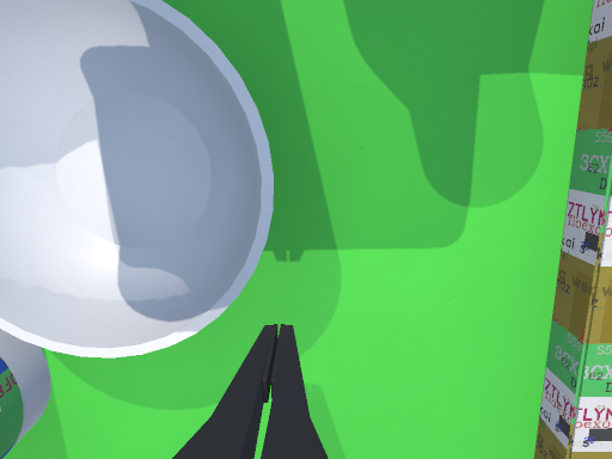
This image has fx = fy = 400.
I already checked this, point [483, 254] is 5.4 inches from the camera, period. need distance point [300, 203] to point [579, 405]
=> I get 4.4 inches.
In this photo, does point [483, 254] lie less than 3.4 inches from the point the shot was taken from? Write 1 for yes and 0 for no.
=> 0
